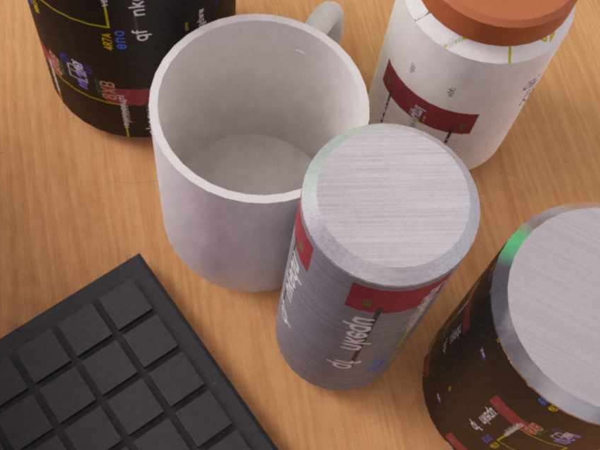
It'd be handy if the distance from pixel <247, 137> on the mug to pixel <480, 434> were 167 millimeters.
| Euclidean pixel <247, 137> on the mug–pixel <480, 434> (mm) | 170 |
